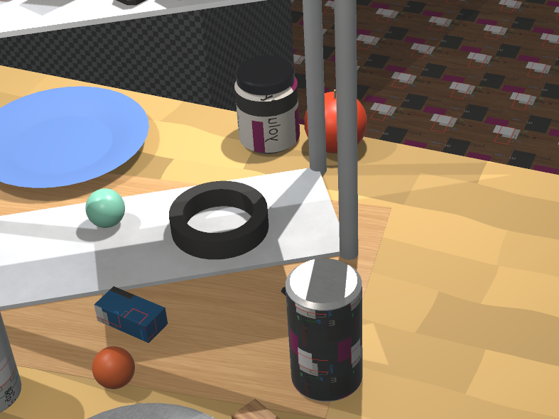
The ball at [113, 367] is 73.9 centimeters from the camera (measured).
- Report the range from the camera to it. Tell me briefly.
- It's 73.9 centimeters.
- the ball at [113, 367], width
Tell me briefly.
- 2.8 centimeters wide.
